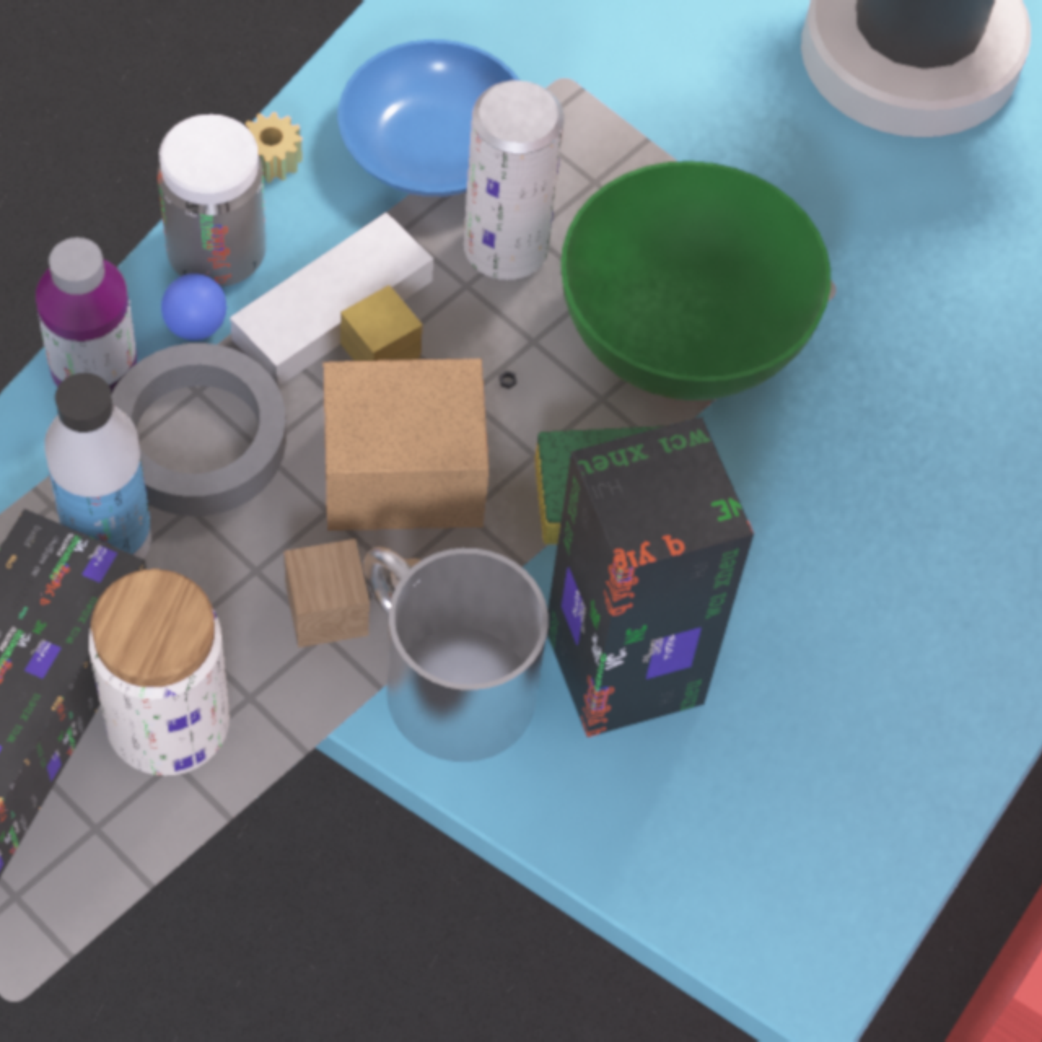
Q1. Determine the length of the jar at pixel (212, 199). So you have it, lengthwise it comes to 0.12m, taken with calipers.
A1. 0.12m

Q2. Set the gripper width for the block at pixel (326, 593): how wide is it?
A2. ~0.05m

